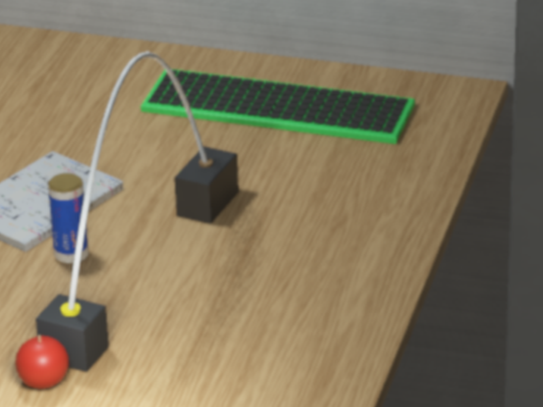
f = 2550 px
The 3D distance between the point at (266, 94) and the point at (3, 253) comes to 1.9 feet.
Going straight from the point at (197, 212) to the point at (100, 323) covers 1.2 feet.
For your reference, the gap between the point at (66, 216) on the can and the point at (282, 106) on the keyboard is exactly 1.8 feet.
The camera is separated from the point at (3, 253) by 12.8 feet.
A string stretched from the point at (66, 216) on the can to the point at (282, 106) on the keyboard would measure 1.8 feet.
